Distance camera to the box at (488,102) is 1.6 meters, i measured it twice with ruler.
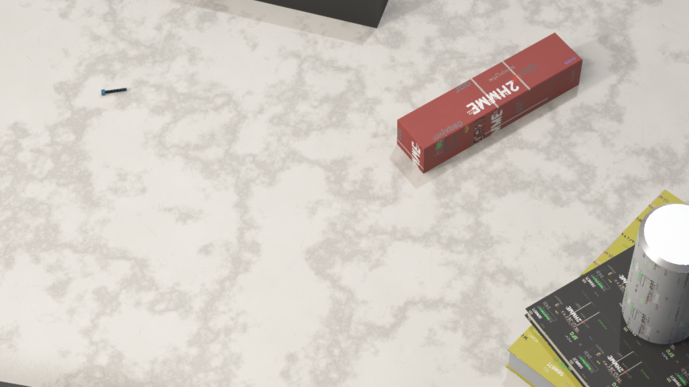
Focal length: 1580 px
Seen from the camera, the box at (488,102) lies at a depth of 1.6 meters.
